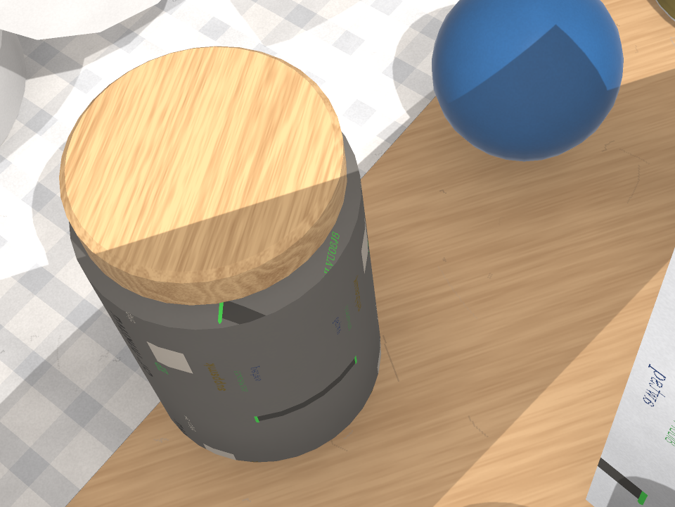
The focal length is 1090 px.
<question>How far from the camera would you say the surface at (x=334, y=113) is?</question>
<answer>271 millimeters</answer>
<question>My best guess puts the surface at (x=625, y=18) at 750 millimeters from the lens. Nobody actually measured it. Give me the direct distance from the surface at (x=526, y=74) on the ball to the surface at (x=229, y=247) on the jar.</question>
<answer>144 millimeters</answer>
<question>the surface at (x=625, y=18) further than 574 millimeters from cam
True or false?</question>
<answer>False</answer>
